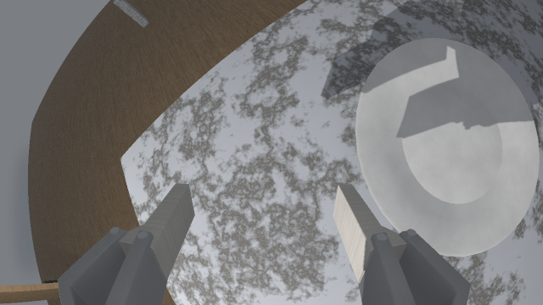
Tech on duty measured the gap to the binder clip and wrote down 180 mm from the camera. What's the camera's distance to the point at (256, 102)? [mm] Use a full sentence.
Seen from the camera, the point at (256, 102) lies at a depth of 241 mm.

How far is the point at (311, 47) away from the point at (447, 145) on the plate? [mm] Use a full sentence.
The Euclidean distance from the point at (447, 145) on the plate to the point at (311, 47) measures 177 mm.

